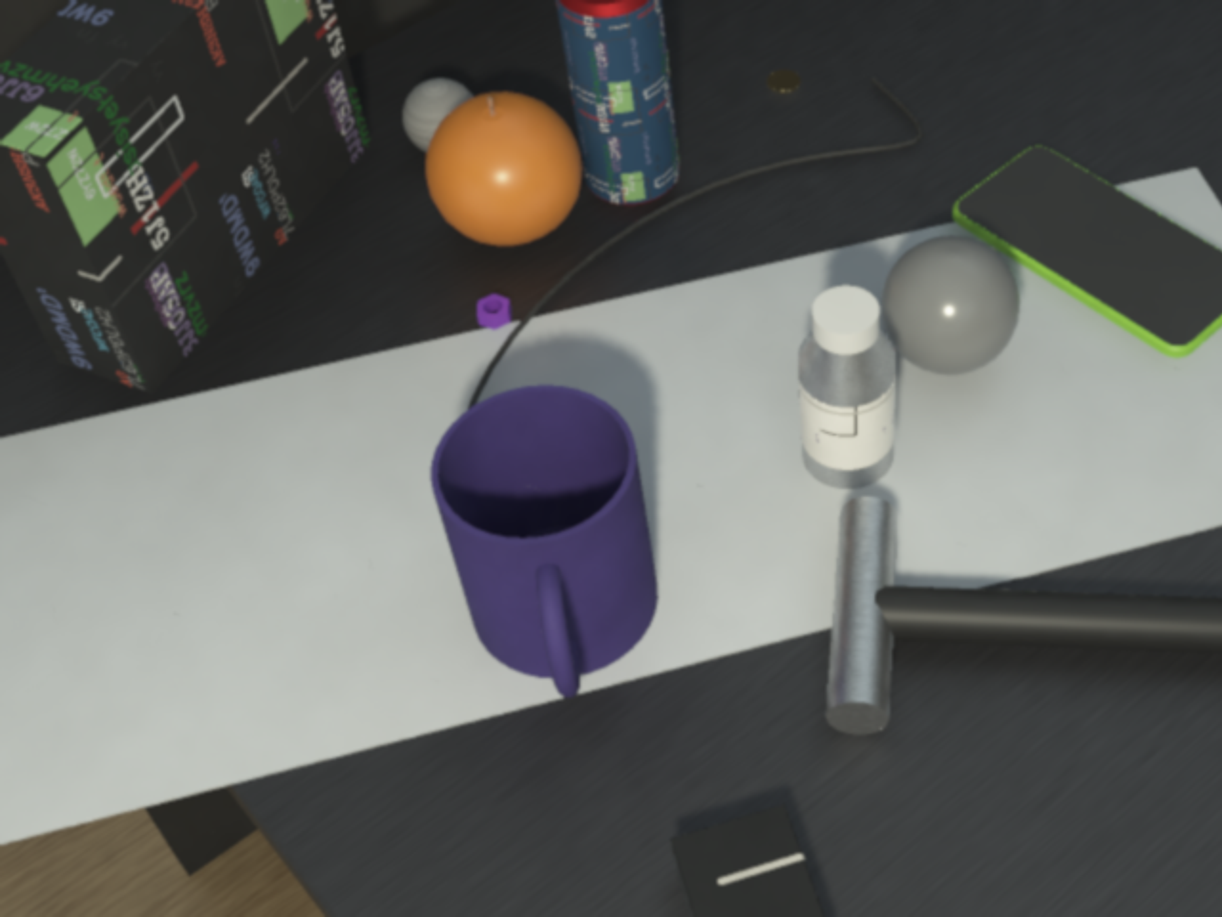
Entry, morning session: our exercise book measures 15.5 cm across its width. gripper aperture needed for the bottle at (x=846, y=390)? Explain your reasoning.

Depth ~ 82.5 cm
Endpoints: (799, 387), (894, 387)
Size in the image = 894 - 799 = 95 px
Focal length ~ 1810 px
Physical size = depth * size in the image / focal length = 82.5 * 95 / 1810 = 4.3 cm
